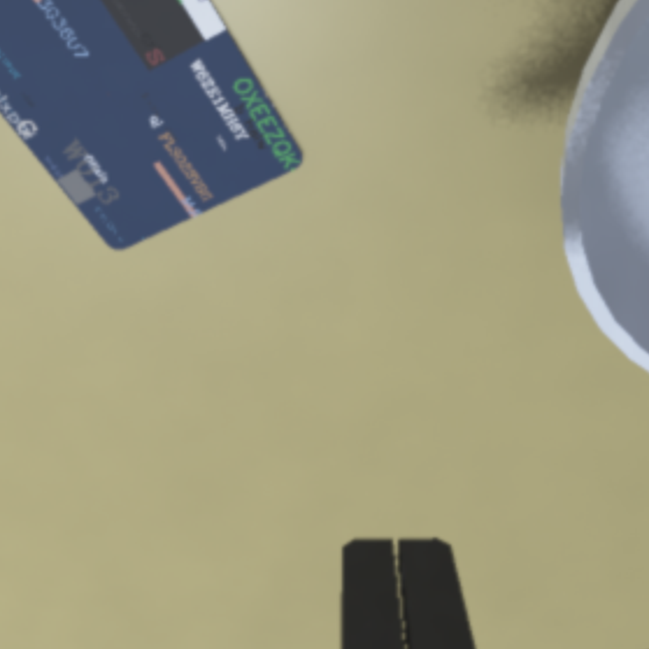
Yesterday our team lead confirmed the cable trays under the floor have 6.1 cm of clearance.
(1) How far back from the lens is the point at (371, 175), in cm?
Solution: About 19.2 cm.
